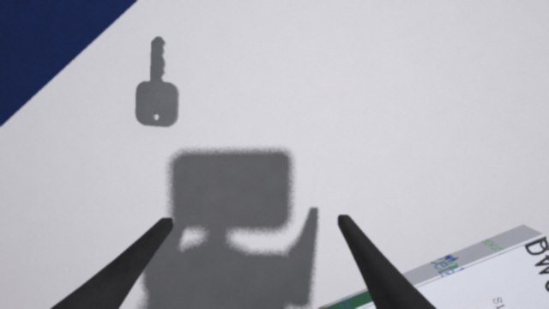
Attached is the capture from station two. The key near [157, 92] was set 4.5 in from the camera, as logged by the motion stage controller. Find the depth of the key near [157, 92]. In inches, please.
4.5
